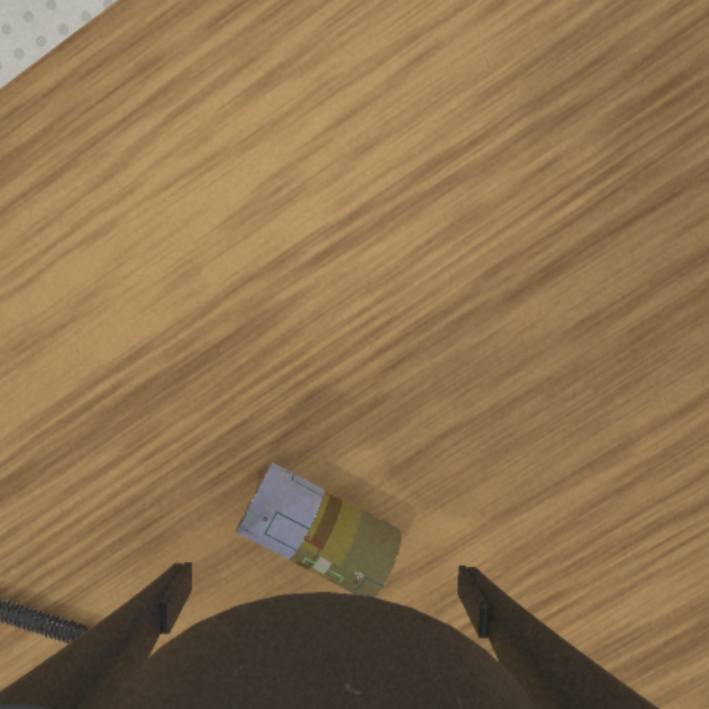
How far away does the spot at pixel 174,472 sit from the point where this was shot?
7.8 inches
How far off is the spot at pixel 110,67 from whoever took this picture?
7.4 inches
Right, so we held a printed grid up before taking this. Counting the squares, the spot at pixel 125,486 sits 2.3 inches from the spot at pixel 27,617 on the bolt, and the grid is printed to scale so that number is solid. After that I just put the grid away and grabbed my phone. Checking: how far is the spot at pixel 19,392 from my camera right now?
7.7 inches
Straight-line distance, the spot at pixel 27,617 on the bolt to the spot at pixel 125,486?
2.3 inches
